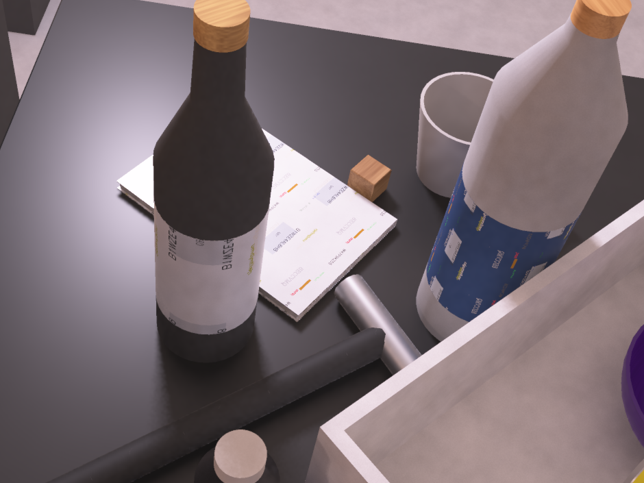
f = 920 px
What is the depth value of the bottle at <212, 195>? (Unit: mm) About 555 millimetres.
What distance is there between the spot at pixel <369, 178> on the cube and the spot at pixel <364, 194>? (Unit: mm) About 18 millimetres.
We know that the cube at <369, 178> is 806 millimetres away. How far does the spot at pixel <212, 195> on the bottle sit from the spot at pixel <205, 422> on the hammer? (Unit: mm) About 178 millimetres.
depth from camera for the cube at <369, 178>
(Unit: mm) 806 millimetres.
